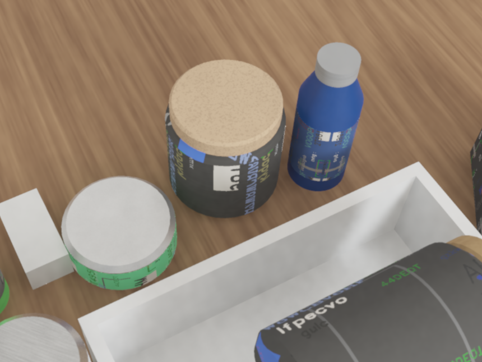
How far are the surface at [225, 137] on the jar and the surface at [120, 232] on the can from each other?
105mm
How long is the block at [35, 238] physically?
71mm
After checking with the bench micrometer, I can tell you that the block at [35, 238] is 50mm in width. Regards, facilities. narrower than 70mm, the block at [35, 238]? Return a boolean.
true
